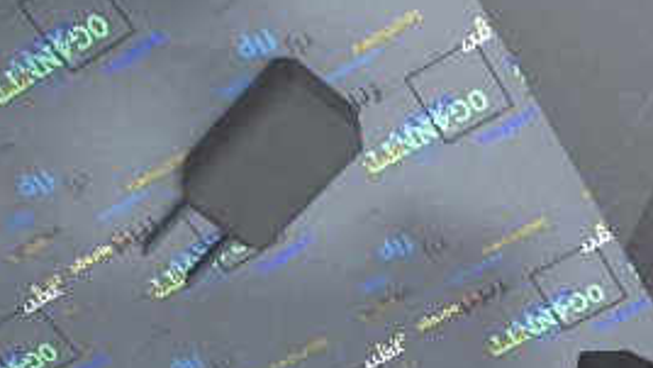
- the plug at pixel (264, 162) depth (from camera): 23 cm
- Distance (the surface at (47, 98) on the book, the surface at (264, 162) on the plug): 5 cm
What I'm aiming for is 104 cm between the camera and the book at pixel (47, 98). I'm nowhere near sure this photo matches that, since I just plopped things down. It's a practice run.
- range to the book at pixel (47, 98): 24 cm
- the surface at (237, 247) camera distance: 26 cm
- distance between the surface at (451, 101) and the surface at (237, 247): 6 cm
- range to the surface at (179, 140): 25 cm
